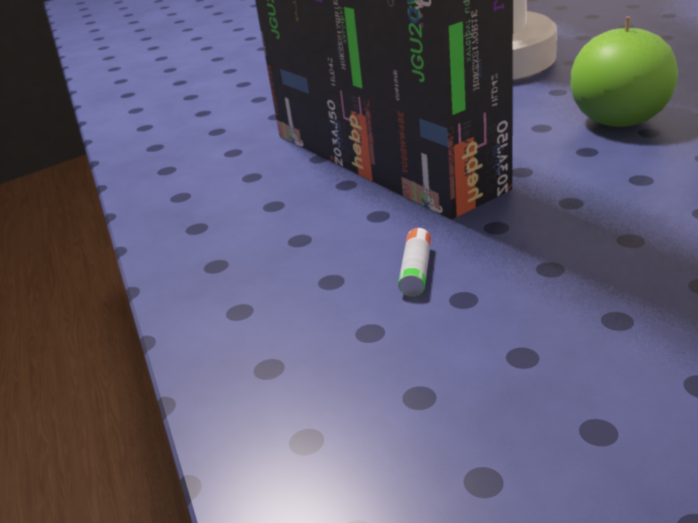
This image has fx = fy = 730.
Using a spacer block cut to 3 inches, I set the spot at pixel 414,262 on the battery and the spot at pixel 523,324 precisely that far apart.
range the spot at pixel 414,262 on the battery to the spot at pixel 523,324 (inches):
3
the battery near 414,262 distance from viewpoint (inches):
18
